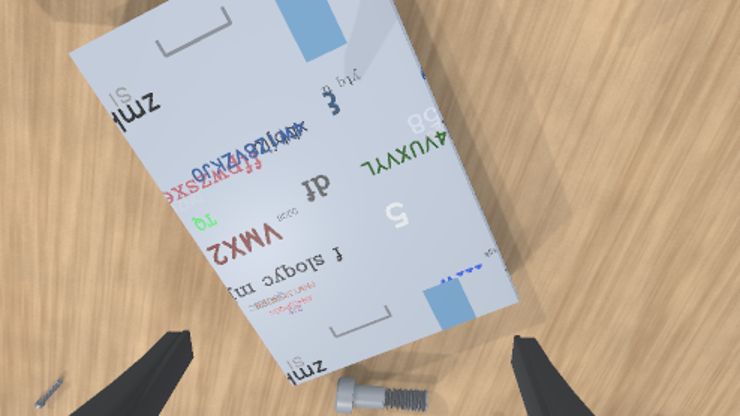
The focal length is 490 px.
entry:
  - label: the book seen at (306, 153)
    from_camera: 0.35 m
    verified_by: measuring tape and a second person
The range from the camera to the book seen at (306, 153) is 0.35 m.
